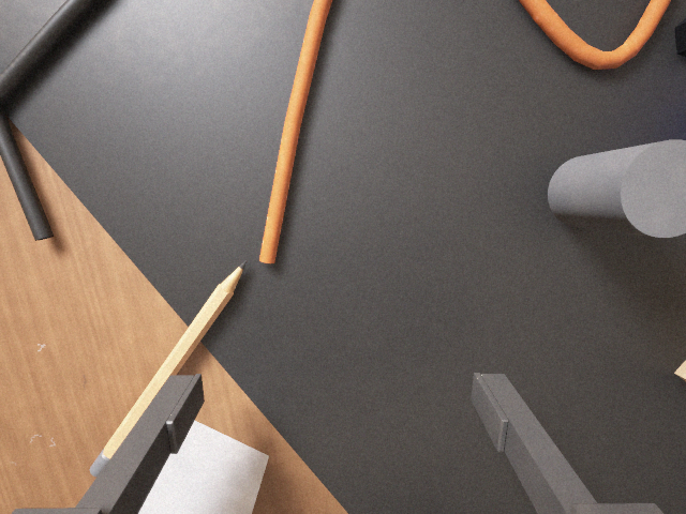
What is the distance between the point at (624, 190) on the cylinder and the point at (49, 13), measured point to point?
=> 206 millimetres
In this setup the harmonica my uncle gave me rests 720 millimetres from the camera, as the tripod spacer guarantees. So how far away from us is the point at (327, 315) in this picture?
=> 162 millimetres
